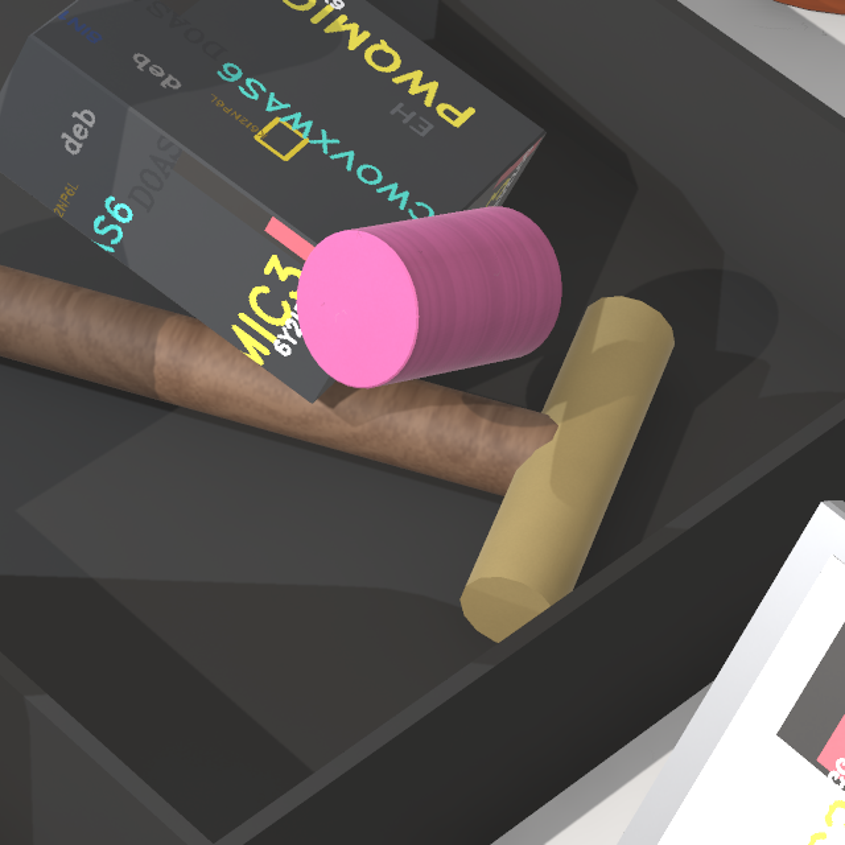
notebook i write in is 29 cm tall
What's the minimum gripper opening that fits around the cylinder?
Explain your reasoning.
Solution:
Depth: about 111.7 cm
Opposite edges: (414, 219), (444, 371)
Apparent span = sqrt((444 - 414)^2 + (371 - 219)^2) = 155 px
Focal length: about 4360 px
Physical span = depth * apparent span / focal length = 111.7 * 155 / 4360 = 4.0 cm
